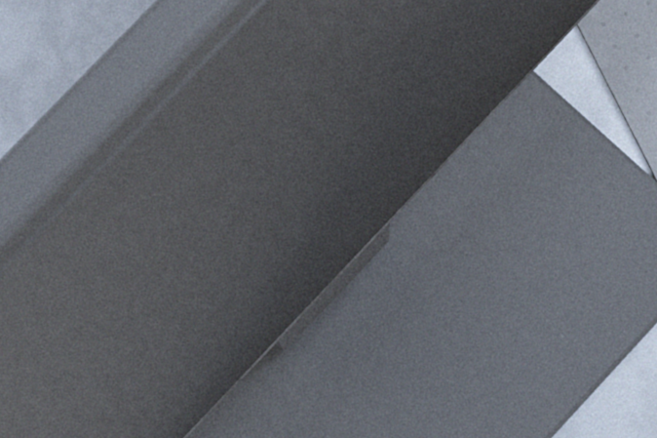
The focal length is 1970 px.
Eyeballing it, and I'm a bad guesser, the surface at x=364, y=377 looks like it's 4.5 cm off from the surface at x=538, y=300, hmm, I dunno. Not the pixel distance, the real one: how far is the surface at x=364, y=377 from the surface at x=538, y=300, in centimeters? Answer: Roughly 6.8 cm
